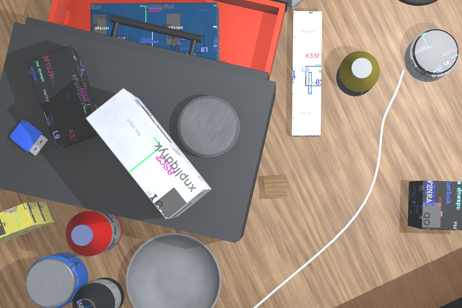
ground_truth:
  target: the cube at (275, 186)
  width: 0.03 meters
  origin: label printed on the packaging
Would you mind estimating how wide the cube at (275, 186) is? 0.03 meters
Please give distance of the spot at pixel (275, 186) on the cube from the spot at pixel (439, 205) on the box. 0.24 meters
